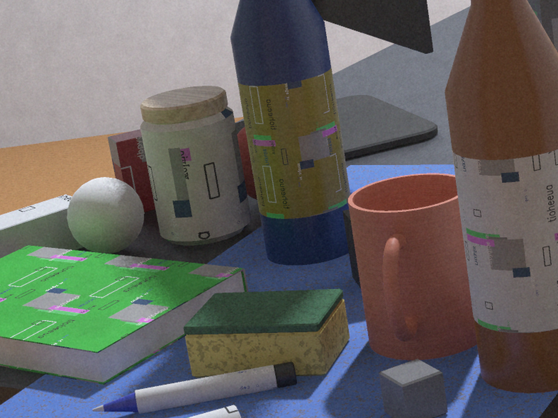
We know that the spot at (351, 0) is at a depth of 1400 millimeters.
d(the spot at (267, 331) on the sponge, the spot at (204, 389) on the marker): 55 millimeters.
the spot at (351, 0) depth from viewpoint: 1400 millimeters.
